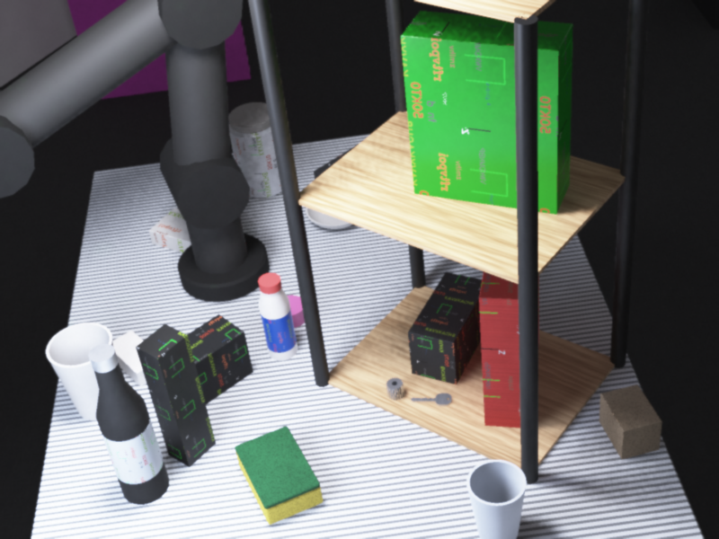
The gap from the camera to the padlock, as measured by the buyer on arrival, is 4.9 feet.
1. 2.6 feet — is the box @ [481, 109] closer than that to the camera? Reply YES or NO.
NO
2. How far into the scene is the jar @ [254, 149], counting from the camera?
6 feet
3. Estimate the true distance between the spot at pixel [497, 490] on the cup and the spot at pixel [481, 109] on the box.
1.4 feet
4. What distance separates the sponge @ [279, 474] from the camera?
4.5 feet
